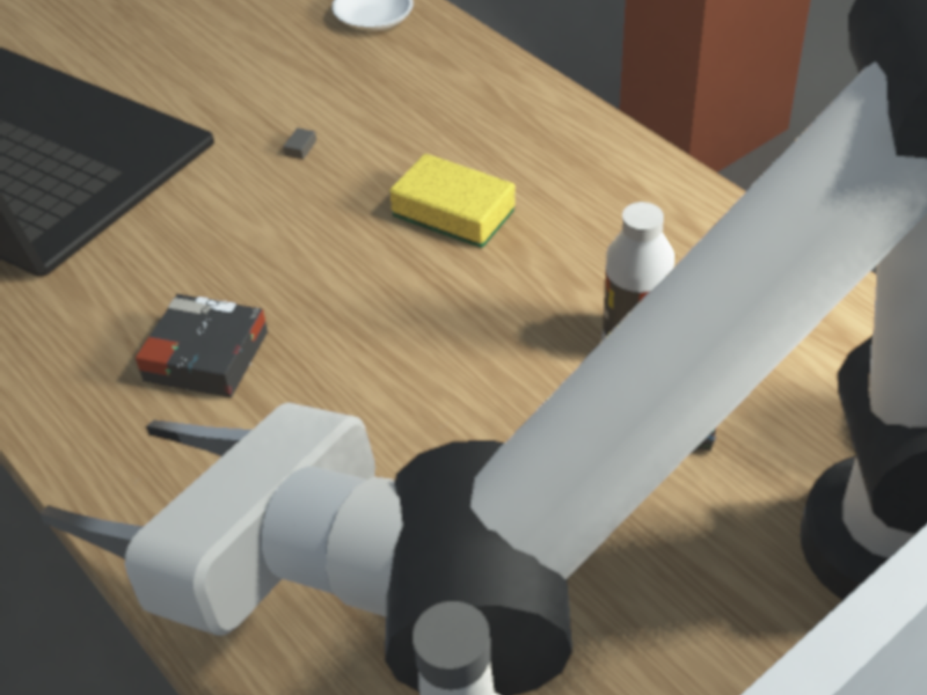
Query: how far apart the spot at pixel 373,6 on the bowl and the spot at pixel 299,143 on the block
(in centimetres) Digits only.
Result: 25.9
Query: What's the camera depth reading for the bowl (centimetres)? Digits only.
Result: 137.3
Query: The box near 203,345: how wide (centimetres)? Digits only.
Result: 8.1
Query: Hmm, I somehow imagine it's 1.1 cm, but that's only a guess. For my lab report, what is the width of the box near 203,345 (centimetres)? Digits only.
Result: 8.1
